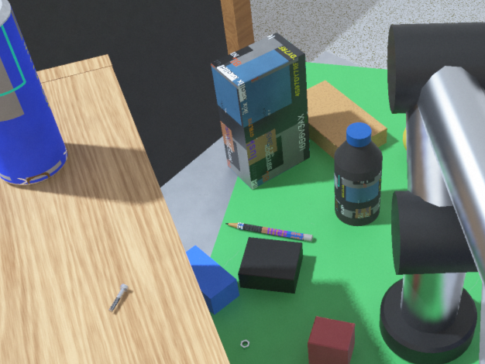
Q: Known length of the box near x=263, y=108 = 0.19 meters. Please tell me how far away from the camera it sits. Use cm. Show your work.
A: Physical size = 19.0 cm (given)
Edge pixels: (255, 42), (277, 175)
Apparent size = sqrt((277 - 255)^2 + (175 - 42)^2) = 135 px
Focal length ≈ 740 px
Depth = focal length * physical size / apparent size = 740 * 19.0 / 135 = 104.1 cm
